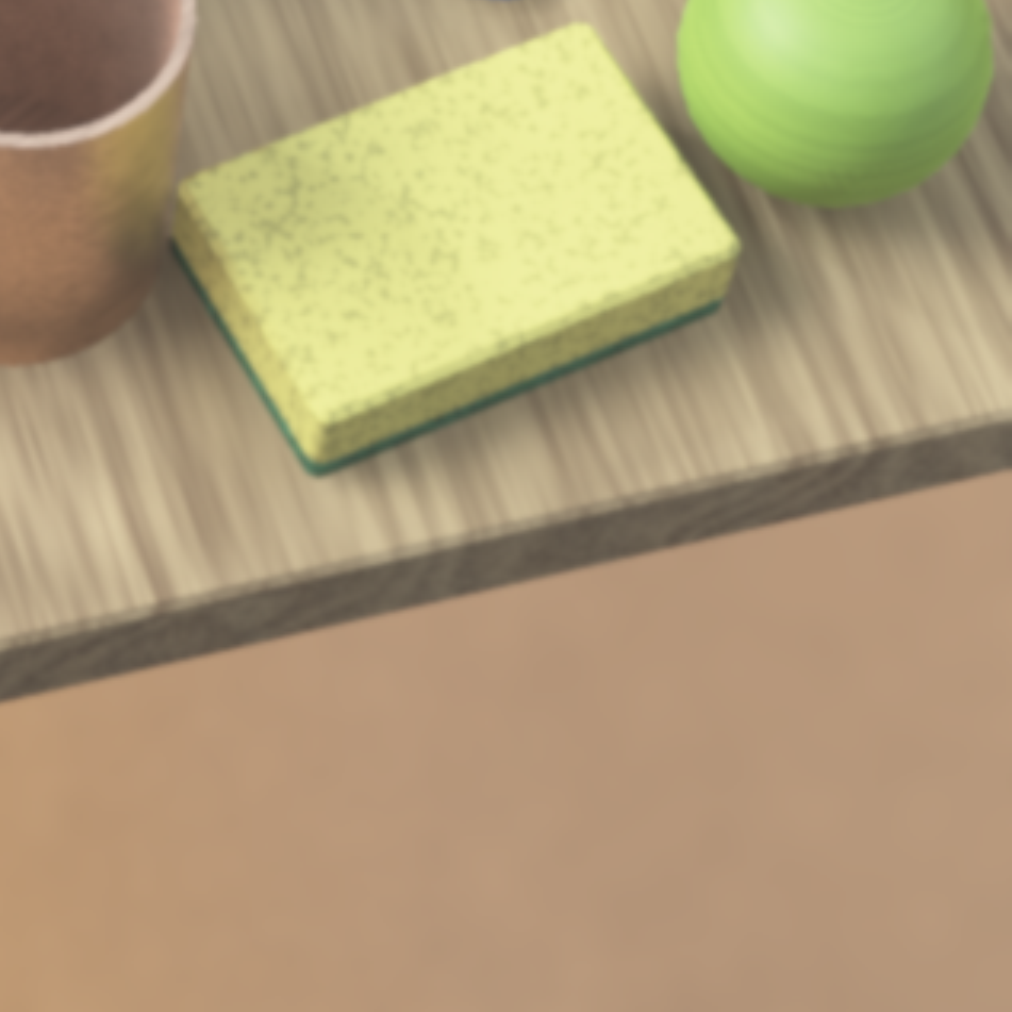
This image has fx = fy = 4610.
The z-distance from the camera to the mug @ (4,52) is 107.8 centimetres.
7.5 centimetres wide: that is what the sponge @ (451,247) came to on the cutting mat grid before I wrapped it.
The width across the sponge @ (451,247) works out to 7.5 centimetres.
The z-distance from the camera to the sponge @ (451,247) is 104.8 centimetres.
